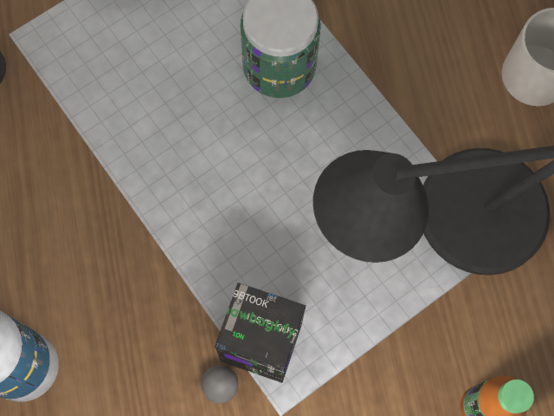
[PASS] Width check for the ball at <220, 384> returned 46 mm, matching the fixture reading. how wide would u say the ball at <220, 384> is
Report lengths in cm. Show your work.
Actual size ≈ 4.6 cm (your figure)
So the width is 4.6 cm.
